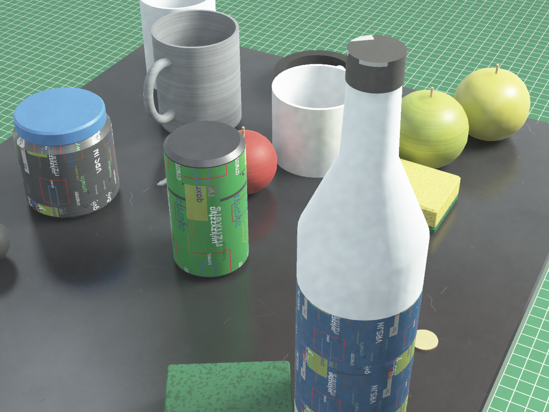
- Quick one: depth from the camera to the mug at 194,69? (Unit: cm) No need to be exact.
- 87 centimeters
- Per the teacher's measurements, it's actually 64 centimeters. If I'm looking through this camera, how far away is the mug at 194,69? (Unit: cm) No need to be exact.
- 64 centimeters
